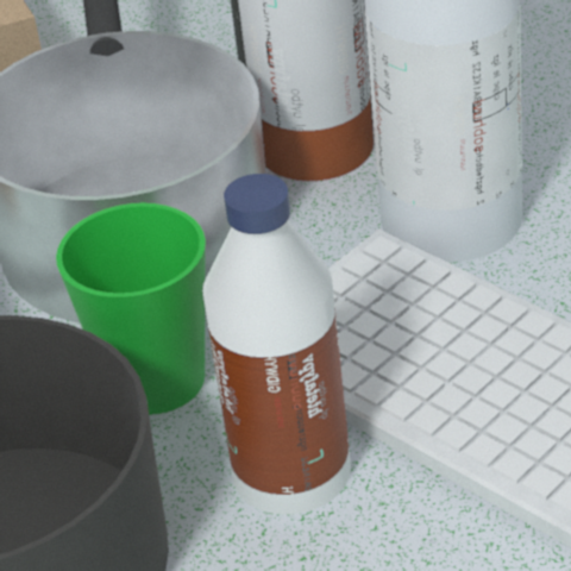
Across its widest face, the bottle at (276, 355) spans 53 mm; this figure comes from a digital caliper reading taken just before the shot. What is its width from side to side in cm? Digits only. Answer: 5.3
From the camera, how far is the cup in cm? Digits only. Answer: 82.7
